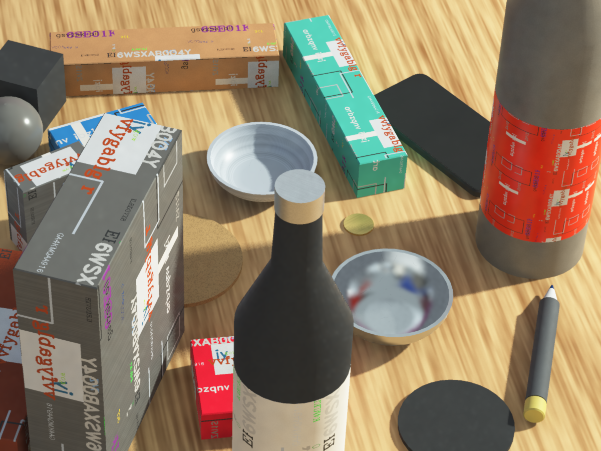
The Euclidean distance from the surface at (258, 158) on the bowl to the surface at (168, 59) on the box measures 12.5 cm.
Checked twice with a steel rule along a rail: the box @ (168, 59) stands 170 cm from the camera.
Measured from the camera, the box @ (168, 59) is 170 cm away.
